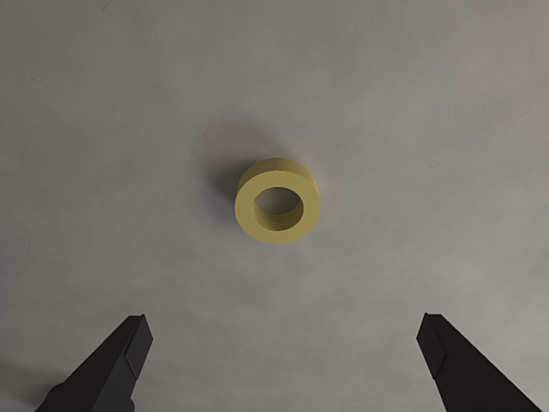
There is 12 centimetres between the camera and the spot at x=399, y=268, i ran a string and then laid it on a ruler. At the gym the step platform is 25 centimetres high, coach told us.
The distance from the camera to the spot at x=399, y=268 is 12 centimetres.
